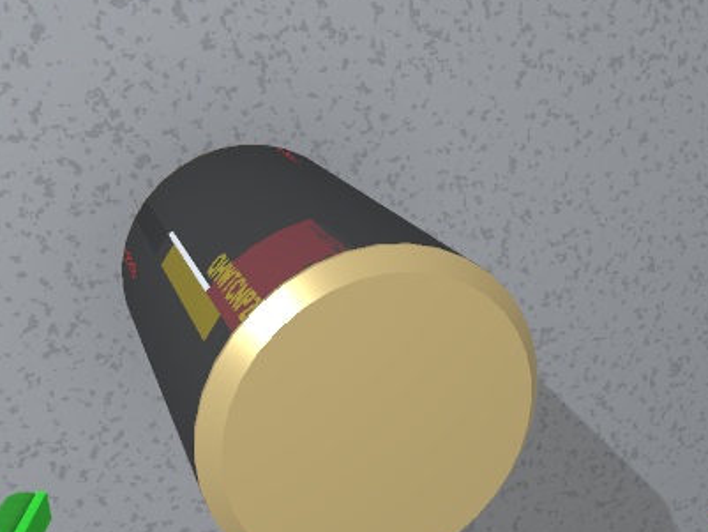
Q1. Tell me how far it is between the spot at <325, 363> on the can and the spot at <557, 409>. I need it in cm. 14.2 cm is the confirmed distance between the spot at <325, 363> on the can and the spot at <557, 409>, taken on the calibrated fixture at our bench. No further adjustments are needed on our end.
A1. 14.2 cm.

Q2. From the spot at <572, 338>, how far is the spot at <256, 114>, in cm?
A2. About 10.9 cm.

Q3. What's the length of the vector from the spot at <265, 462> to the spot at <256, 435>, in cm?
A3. About 0.4 cm.

